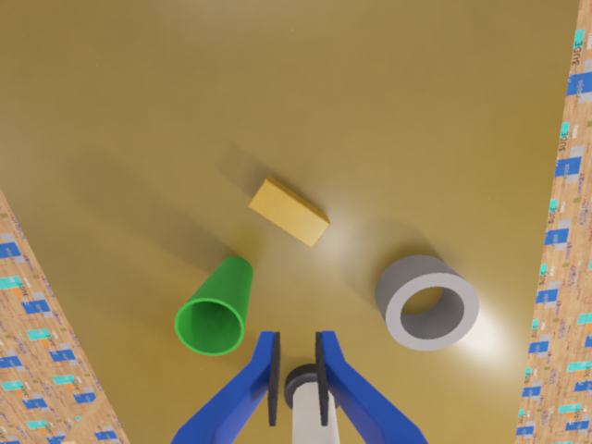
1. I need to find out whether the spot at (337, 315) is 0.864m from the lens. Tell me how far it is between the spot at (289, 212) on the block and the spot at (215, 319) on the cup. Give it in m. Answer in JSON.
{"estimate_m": 0.148}
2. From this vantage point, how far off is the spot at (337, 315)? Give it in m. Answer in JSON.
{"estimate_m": 0.365}
